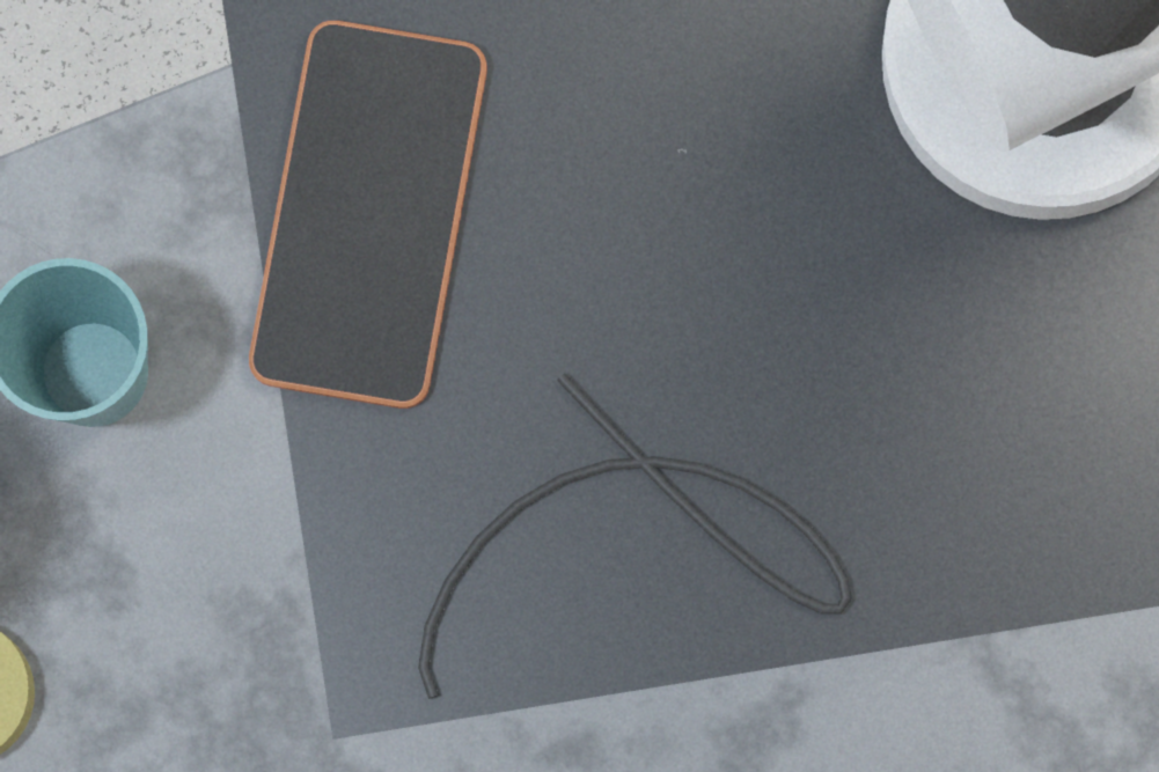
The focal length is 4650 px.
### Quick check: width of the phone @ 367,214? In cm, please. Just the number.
8

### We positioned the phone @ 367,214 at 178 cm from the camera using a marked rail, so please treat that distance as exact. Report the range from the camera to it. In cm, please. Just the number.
178

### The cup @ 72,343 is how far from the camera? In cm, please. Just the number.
178

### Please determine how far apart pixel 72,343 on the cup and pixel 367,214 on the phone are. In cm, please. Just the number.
12

